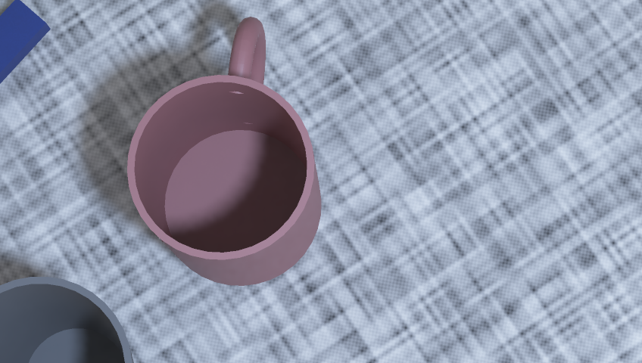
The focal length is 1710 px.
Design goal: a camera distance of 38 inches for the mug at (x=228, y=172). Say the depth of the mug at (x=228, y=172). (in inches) 31.9 inches or so.
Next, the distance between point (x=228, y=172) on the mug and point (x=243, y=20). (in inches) Around 3.8 inches, point to point.
